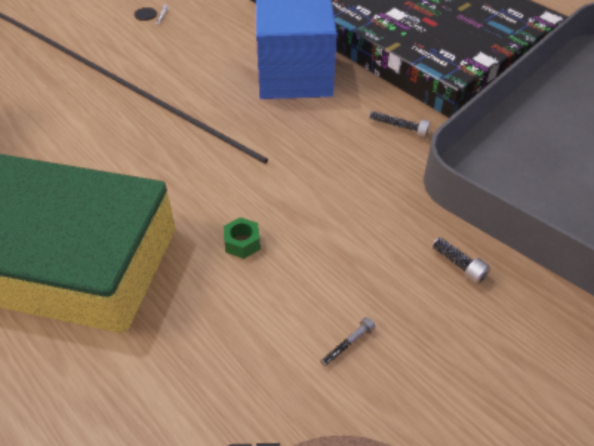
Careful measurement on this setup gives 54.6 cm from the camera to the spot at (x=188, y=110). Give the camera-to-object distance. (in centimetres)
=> 54.6
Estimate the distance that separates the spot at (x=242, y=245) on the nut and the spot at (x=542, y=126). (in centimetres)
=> 28.1
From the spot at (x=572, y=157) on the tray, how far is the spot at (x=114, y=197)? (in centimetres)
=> 35.5
